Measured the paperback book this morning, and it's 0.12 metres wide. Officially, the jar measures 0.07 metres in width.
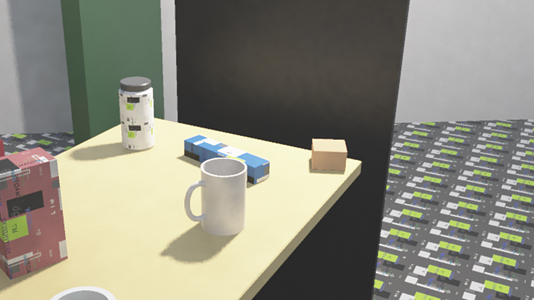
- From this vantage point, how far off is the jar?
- The camera is 1.32 metres from the jar.
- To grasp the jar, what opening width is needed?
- That's given as 0.07 metres.
